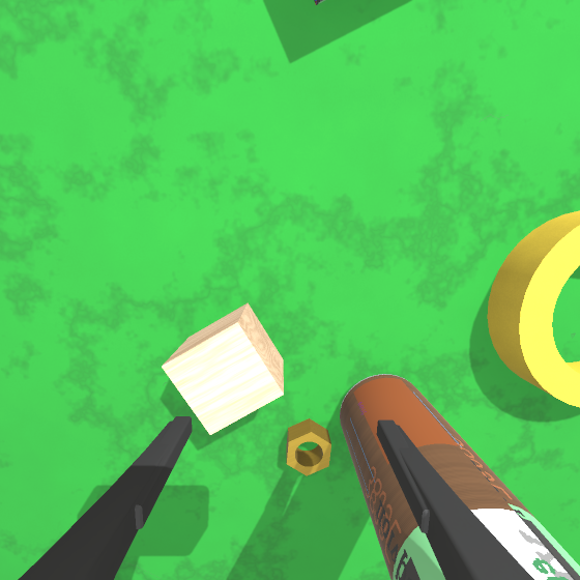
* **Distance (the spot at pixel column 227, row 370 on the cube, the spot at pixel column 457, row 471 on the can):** 9.7 cm
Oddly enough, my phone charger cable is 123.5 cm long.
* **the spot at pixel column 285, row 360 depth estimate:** 17.8 cm
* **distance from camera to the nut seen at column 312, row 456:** 18.3 cm
